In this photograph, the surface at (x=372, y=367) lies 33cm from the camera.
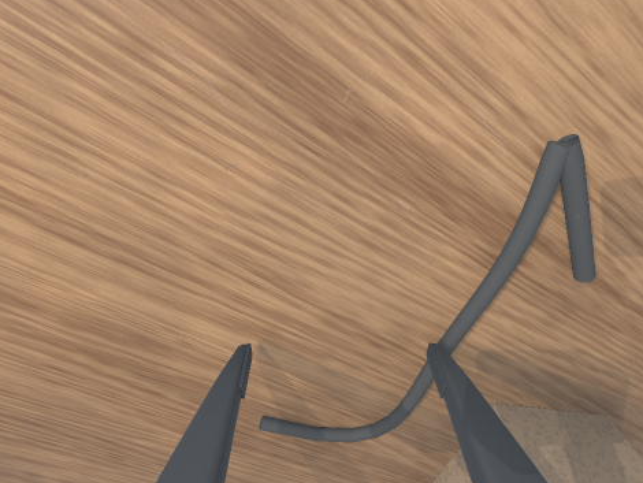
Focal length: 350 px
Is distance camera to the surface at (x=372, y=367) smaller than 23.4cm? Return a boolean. false
